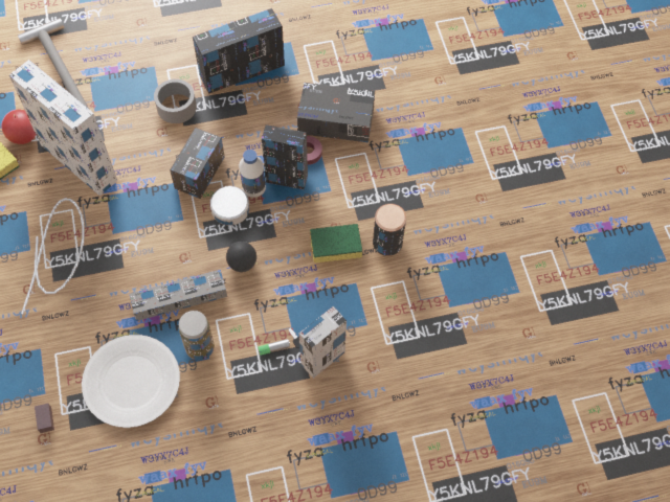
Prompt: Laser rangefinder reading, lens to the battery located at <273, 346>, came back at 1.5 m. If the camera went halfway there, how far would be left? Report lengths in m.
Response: 0.75 m

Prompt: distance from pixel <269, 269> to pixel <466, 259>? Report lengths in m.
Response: about 0.32 m

